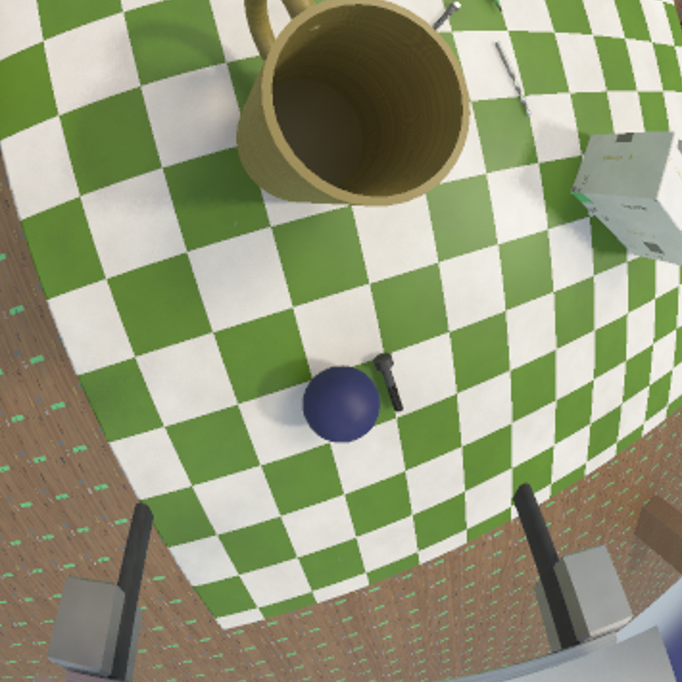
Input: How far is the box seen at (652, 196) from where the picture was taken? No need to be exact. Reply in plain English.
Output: The camera depth at the box seen at (652, 196) is 21 cm.
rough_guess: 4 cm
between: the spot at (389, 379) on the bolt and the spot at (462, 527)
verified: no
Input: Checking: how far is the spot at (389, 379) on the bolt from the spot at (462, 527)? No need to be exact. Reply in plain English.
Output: Measured in 3D, the distance from the spot at (389, 379) on the bolt to the spot at (462, 527) is 17 cm.
